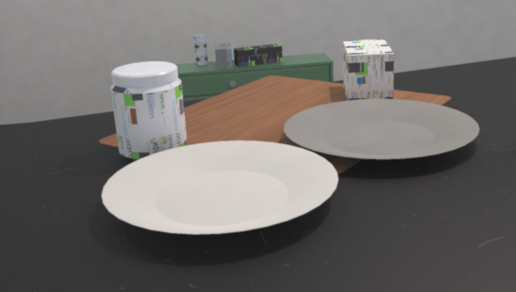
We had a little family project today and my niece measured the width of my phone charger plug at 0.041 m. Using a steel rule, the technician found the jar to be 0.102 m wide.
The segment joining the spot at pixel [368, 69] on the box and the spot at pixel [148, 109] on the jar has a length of 0.437 m.
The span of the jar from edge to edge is 0.102 m.
